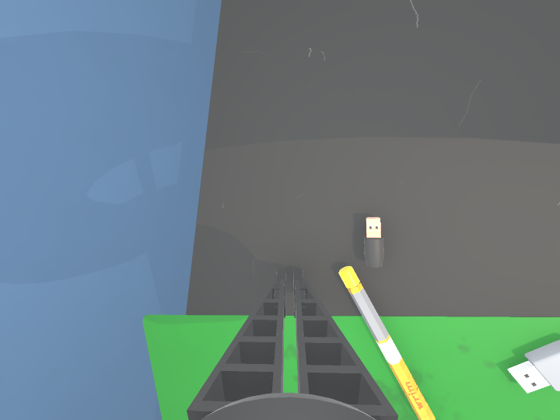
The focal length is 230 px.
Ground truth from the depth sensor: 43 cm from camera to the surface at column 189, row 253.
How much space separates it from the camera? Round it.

43 cm

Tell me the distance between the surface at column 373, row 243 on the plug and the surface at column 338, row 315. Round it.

~5 cm

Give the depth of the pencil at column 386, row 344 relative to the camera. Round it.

~12 cm

